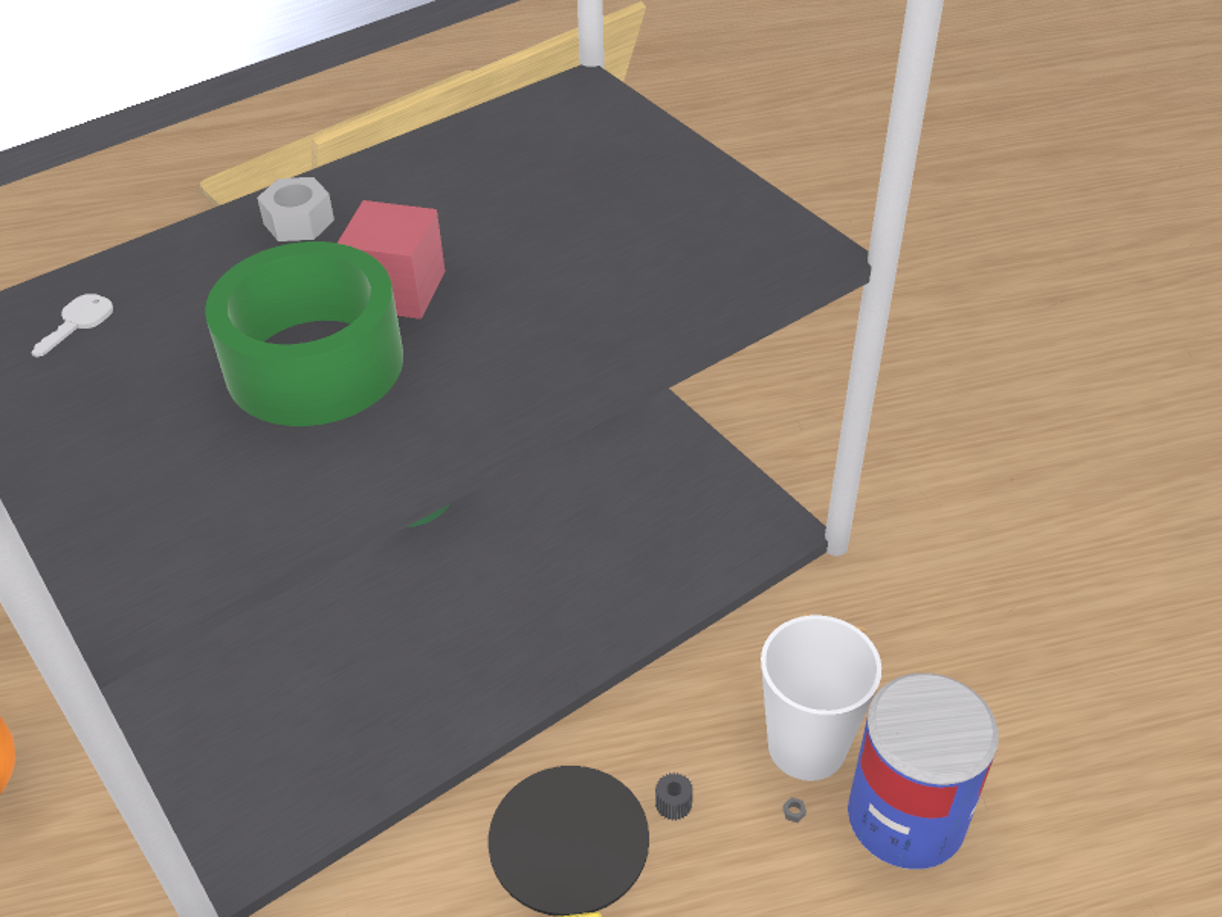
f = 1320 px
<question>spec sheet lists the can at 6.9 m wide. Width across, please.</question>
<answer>Roughly 6.9 centimetres. The 6.9 m figure must have the wrong number or unit.</answer>
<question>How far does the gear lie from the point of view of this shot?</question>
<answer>82.7 centimetres.</answer>
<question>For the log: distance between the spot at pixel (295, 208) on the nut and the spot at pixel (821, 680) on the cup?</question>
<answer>44.9 centimetres.</answer>
